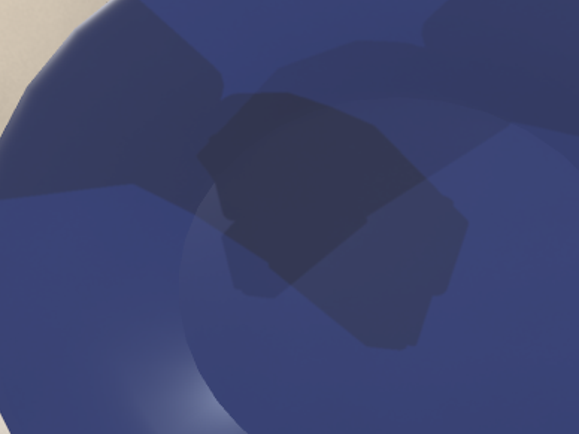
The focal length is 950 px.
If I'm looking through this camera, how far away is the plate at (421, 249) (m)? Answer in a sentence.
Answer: The plate at (421, 249) sits 0.17 m from the camera.
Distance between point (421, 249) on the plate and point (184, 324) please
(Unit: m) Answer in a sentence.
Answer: Between point (421, 249) on the plate and point (184, 324), the distance is 0.049 m.
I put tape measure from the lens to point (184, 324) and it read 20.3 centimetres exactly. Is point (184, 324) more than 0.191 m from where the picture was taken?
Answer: yes
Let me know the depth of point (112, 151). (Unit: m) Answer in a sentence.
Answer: The camera sees point (112, 151) at a depth of 0.177 m.
